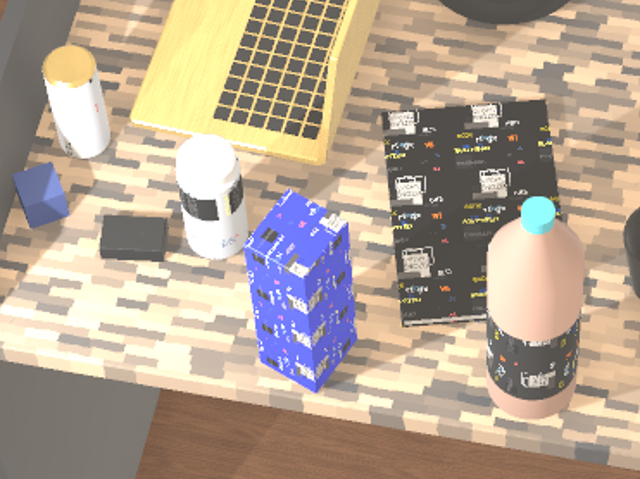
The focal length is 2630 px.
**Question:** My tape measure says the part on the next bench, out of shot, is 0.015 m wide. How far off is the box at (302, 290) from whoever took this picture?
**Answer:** Around 2.4 m.

